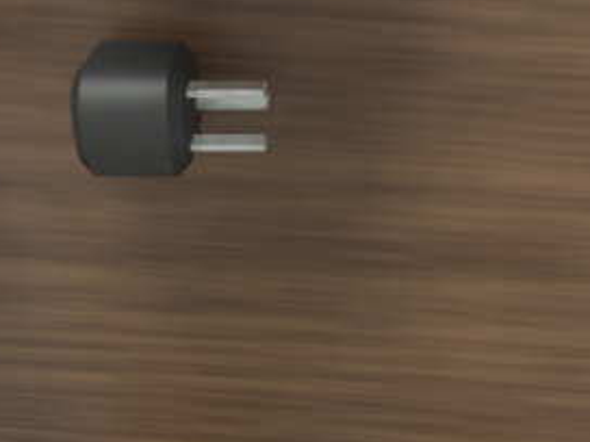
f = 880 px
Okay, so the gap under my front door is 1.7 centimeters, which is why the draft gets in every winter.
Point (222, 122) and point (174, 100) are 3.8 centimeters apart.
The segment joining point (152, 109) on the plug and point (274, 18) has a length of 4.4 centimeters.
